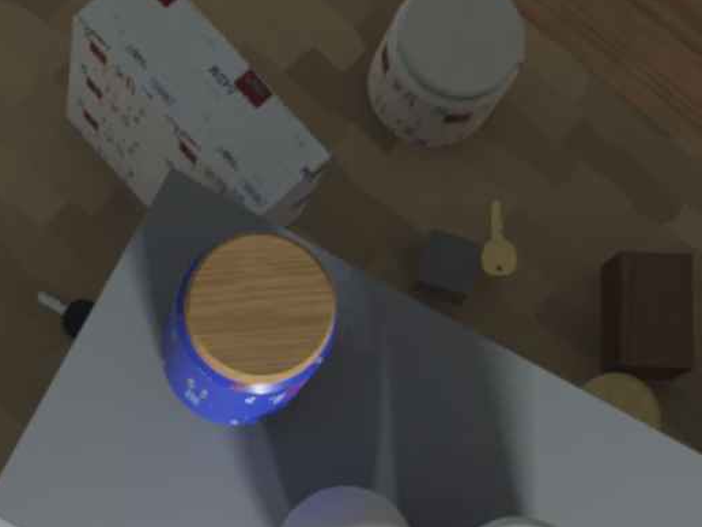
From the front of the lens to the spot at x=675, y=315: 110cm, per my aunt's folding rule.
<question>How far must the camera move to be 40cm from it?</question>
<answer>70cm</answer>
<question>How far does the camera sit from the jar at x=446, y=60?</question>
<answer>around 105.5cm</answer>
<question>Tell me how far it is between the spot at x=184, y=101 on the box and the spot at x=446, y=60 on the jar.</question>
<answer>around 14.6cm</answer>
